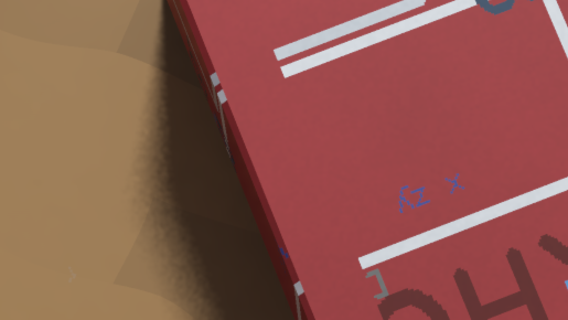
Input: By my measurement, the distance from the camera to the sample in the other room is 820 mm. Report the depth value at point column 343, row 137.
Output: The depth is 522 mm.
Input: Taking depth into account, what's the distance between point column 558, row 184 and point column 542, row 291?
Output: It comes to 14 mm.
